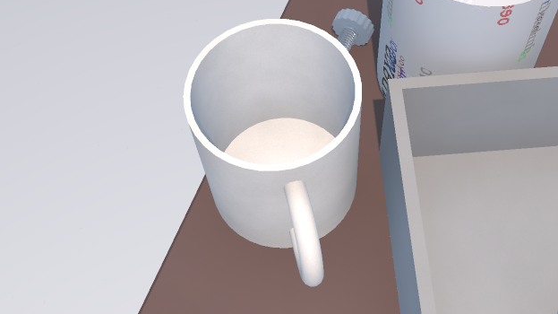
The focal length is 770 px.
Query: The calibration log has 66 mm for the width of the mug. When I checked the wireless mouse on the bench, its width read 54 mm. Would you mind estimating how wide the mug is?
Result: 66 mm wide.
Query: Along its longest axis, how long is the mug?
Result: 102 mm.
